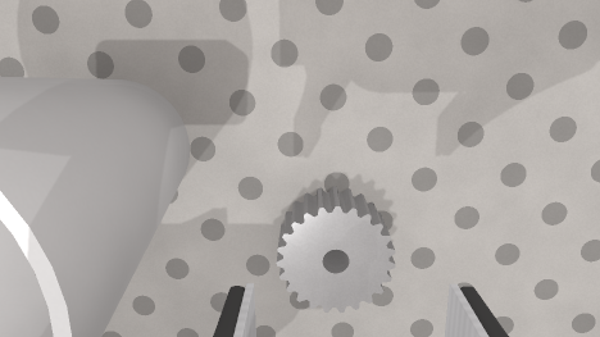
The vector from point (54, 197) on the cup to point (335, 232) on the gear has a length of 11 cm.
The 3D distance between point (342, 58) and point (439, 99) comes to 4 cm.
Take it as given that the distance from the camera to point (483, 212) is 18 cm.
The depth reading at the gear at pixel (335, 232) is 16 cm.
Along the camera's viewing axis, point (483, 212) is 18 cm out.
